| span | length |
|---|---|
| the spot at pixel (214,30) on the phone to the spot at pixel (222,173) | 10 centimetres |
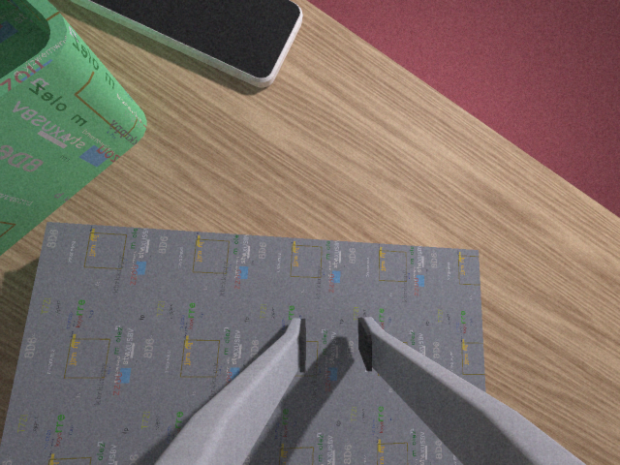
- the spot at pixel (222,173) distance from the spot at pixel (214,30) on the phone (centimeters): 10
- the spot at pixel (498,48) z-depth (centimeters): 122
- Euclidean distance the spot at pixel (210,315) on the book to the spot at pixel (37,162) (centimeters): 11
